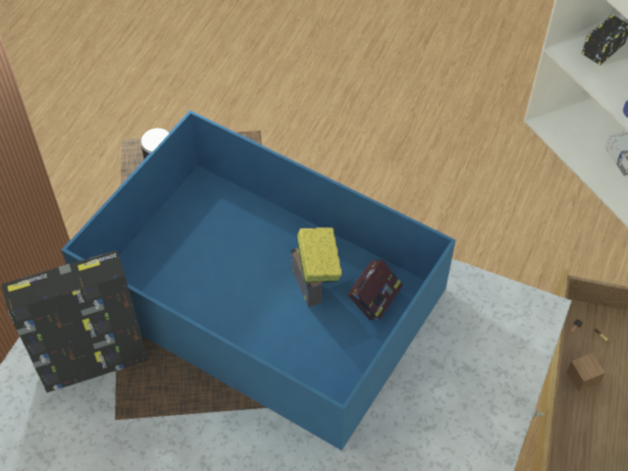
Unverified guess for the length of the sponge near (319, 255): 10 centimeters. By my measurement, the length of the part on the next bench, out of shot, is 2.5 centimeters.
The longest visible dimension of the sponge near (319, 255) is 11 centimeters.
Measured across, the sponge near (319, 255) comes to 7 centimeters.
